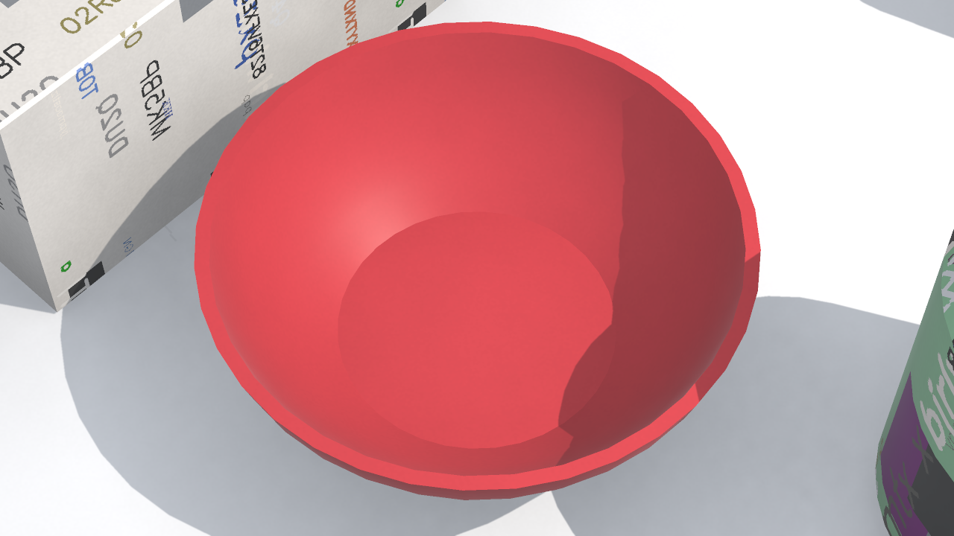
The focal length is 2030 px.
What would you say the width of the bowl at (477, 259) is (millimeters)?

112

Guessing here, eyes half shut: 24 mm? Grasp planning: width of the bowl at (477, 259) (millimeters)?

112

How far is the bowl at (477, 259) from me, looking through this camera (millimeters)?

441

